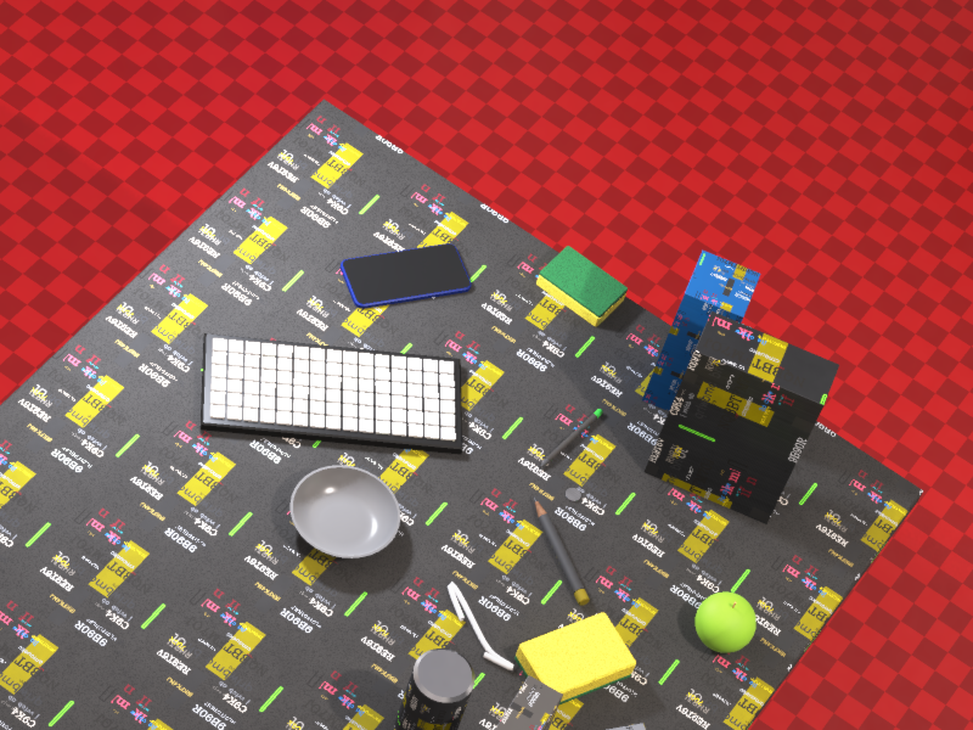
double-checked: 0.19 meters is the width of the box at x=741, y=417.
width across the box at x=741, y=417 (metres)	0.19
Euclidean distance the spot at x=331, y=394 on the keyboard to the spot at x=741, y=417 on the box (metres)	0.59
